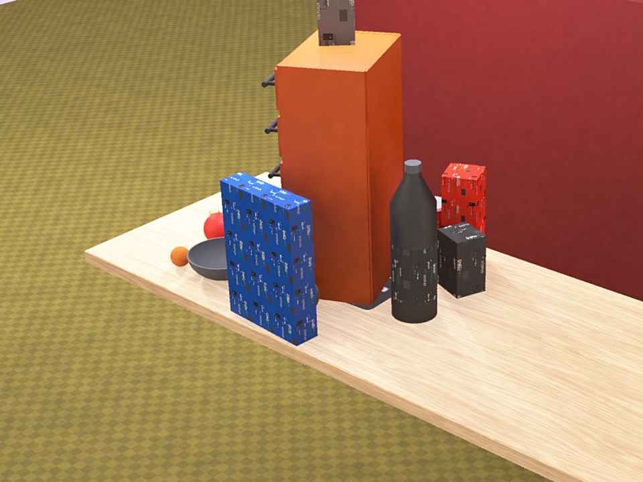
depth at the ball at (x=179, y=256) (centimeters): 263
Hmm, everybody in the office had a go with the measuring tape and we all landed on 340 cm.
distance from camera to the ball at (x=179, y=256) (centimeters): 340
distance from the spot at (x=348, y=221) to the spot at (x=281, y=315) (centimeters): 29
